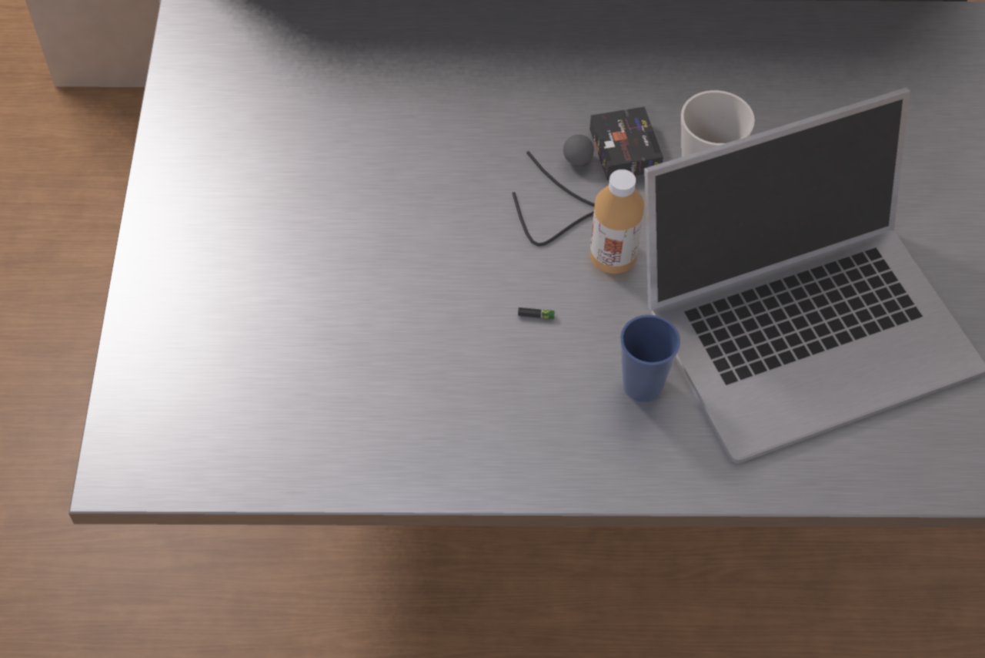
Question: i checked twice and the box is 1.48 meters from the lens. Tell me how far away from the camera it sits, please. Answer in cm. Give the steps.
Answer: Distance from the camera = 148.0 cm (given)
There's nothing to calculate: the depth is 148.0 cm.
